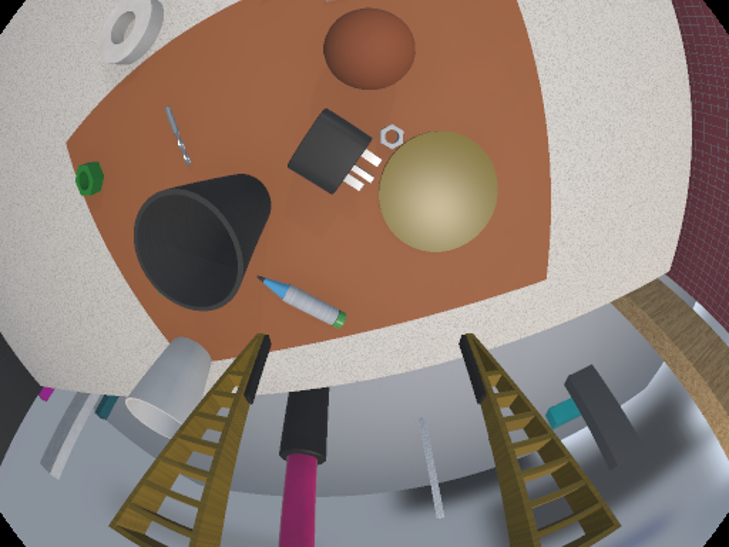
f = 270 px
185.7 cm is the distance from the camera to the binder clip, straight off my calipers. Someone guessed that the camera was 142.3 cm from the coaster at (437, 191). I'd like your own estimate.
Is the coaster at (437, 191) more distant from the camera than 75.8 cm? No.
